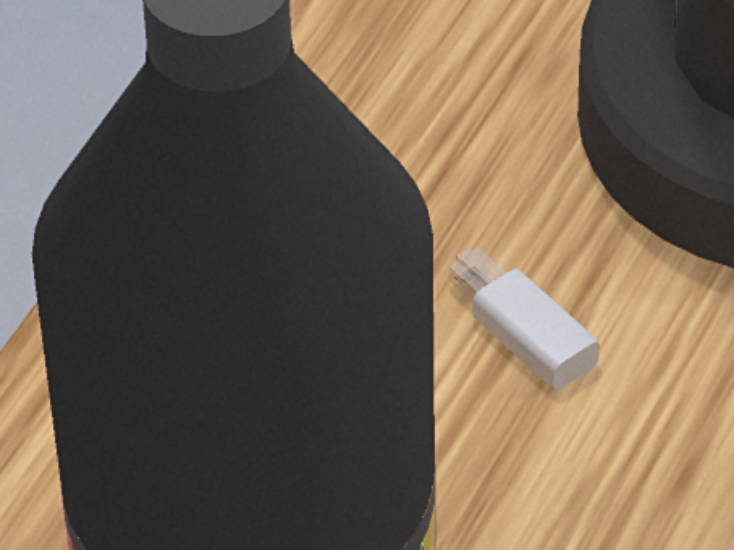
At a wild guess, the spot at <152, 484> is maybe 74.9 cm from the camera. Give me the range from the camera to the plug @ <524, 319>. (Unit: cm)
It's 110 cm away.
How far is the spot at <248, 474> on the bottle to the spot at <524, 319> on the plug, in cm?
The distance is about 29.6 cm.
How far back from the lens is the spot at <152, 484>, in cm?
It's about 82.3 cm away.
